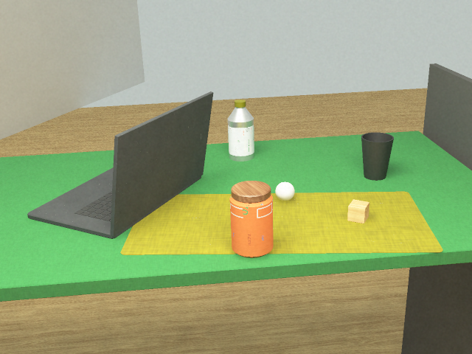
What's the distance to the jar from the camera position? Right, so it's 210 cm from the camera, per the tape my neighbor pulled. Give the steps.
Distance from the camera ≈ 210.0 cm (from the question)
Answer: 210.0 cm
